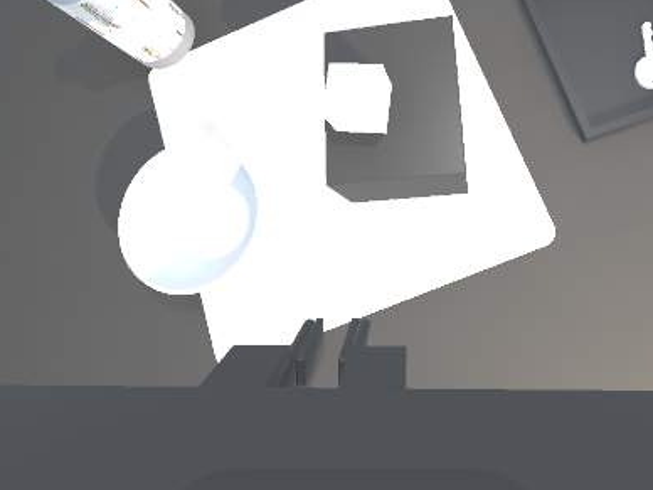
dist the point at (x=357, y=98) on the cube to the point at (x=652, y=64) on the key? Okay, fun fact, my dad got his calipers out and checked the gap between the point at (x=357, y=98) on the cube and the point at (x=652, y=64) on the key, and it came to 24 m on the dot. Roughly 23.6 centimetres. The 24 m figure must have the wrong number or unit.
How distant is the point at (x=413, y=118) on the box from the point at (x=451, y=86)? 3.4 centimetres
